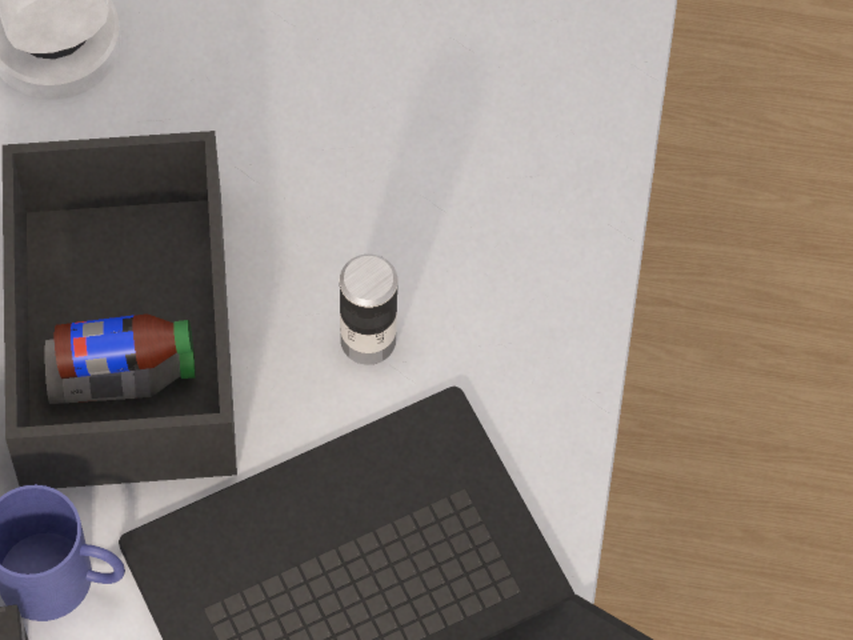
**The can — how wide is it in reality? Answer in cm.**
5 cm

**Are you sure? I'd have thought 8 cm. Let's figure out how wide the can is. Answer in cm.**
5 cm

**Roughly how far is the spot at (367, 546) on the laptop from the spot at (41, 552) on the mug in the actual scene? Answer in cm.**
30 cm

